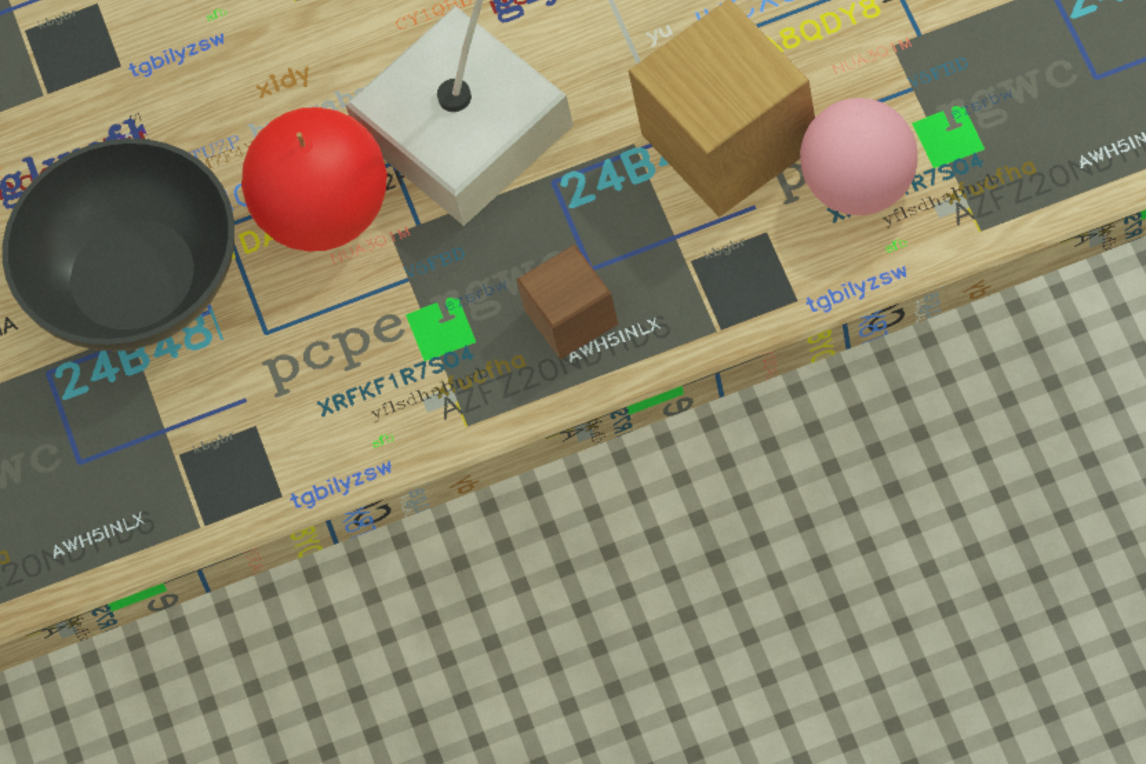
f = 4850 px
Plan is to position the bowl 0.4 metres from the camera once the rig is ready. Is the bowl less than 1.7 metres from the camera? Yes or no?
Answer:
no
